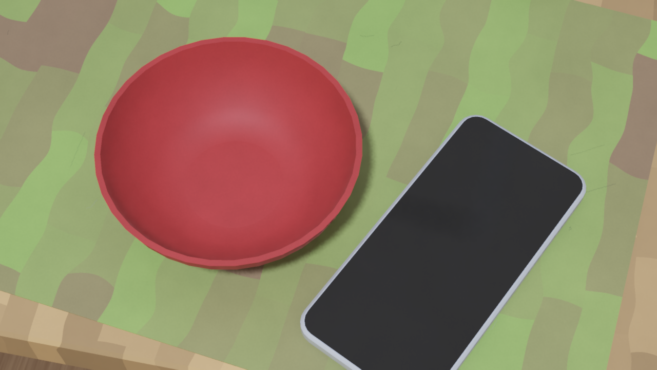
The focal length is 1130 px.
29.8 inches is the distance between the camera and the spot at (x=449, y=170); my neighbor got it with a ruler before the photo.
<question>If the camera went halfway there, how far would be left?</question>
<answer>14.9 inches.</answer>
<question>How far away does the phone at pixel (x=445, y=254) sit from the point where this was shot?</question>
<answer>28.6 inches.</answer>
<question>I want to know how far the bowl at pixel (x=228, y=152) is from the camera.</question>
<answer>30.3 inches.</answer>
